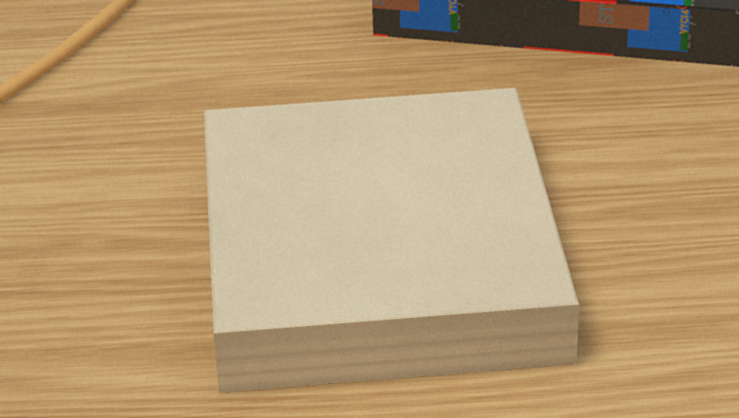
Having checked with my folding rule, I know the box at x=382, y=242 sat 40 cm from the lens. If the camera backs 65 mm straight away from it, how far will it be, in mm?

That would be 465 mm.

